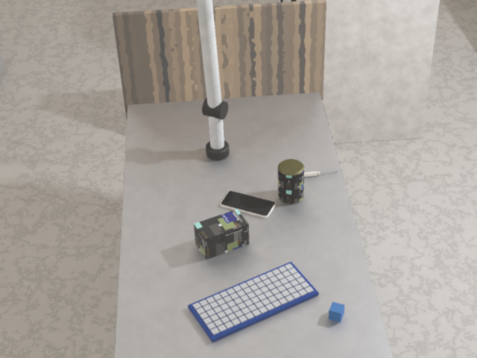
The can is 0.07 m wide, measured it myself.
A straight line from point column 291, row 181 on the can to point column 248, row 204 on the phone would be 0.14 m long.
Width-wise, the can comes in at 0.07 m.
